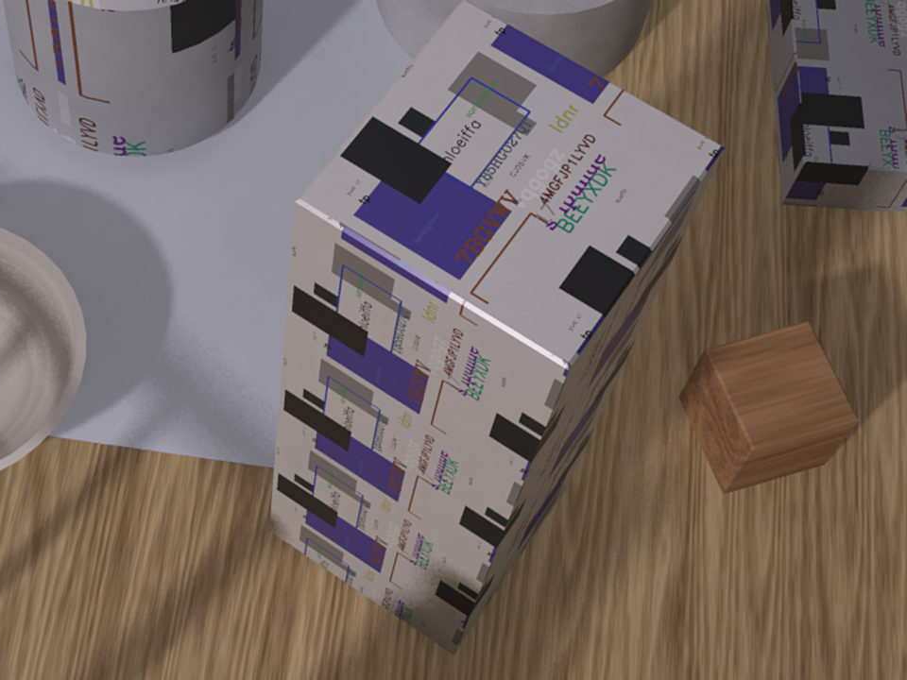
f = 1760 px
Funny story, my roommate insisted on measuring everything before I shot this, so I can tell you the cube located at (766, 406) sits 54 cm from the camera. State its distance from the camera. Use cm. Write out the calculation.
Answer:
Distance from the camera ~ 54.0 cm (as stated)
Answer: 54.0 cm
